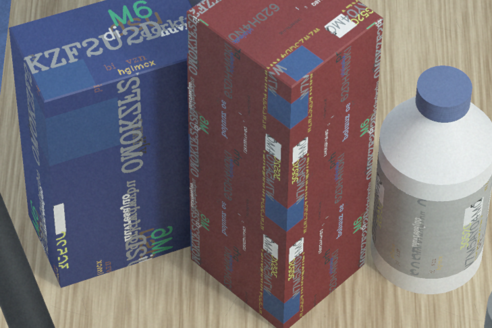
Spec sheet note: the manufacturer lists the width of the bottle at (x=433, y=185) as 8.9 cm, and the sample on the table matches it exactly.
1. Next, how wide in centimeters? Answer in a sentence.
Edge to edge, the bottle at (x=433, y=185) spans 8.9 cm.
